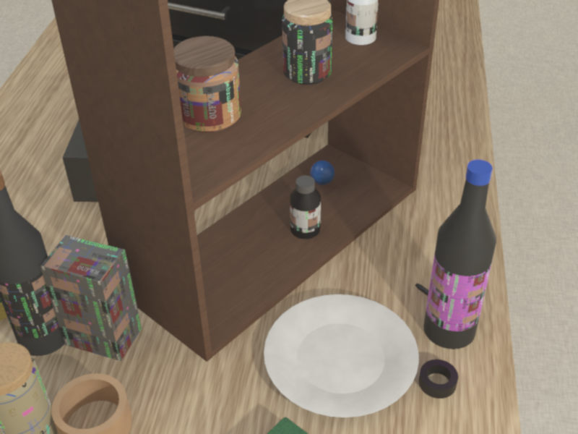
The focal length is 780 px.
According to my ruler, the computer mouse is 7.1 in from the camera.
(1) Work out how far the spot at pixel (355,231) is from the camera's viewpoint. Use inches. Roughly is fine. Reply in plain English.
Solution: Relative to the camera, the spot at pixel (355,231) sits at a depth of 51 in.
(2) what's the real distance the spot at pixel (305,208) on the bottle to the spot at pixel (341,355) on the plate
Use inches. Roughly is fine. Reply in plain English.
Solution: As the crow flies, the spot at pixel (305,208) on the bottle to the spot at pixel (341,355) on the plate is 10 in.
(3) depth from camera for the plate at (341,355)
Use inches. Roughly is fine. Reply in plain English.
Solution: The camera sees the plate at (341,355) at a depth of 44 in.
